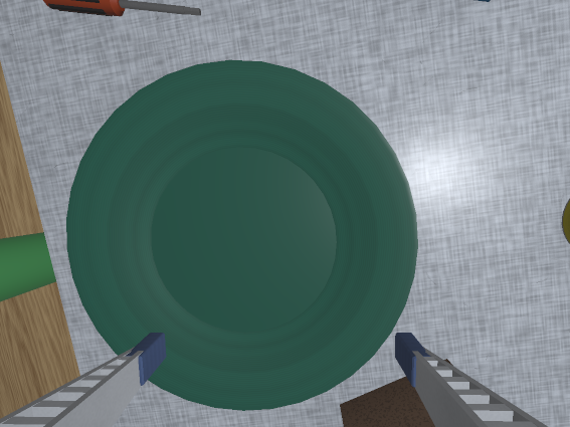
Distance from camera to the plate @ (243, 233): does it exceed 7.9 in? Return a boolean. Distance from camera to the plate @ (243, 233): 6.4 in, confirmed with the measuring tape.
False
